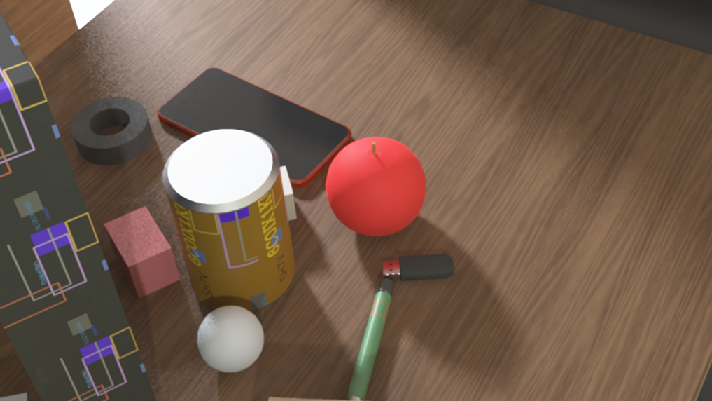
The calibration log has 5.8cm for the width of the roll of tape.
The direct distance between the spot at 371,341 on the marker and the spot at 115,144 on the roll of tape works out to 27.3cm.
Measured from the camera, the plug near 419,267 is 72.2cm away.
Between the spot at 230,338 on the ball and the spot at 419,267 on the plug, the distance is 14.6cm.
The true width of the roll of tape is 5.8cm.
